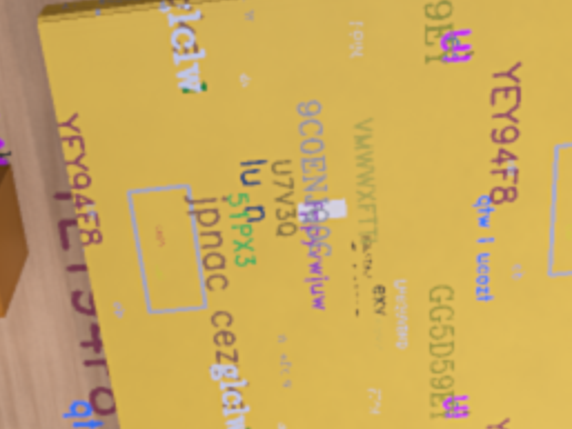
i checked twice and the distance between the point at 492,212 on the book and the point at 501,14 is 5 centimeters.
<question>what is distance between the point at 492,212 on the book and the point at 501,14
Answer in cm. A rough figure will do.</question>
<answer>5 centimeters</answer>
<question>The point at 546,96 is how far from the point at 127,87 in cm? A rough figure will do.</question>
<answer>around 10 centimeters</answer>
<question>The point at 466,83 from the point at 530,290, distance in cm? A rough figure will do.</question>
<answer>around 6 centimeters</answer>
